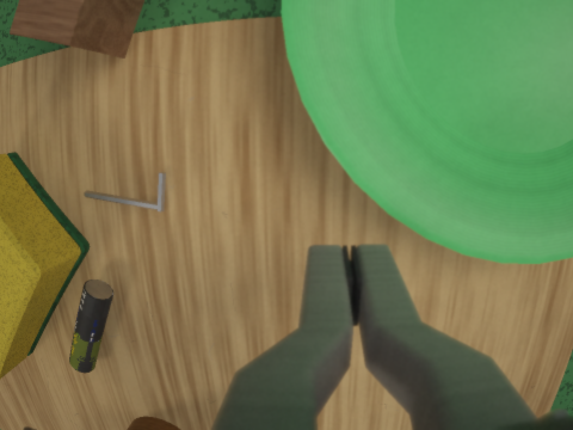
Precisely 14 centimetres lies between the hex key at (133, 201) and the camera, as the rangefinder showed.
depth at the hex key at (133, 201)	14 centimetres.
